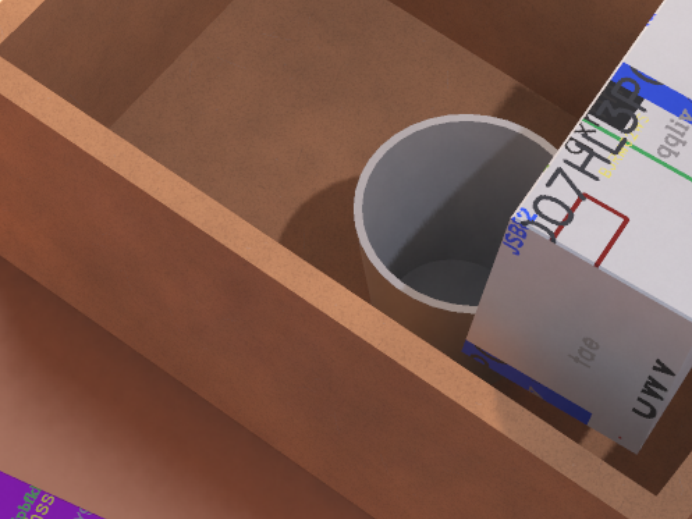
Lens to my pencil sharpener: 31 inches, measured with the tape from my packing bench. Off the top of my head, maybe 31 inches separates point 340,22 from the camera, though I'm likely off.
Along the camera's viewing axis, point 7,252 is 40 inches out.
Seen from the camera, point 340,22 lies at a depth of 43 inches.
